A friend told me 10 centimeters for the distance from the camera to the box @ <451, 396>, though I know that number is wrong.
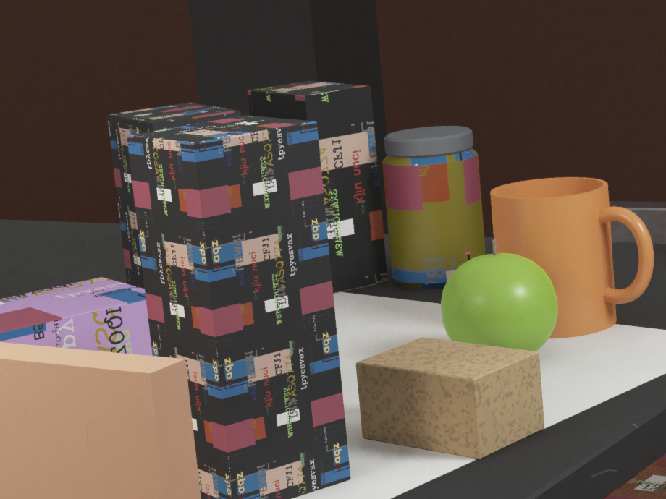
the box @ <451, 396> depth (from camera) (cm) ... 98.1
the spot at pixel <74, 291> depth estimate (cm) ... 121.3
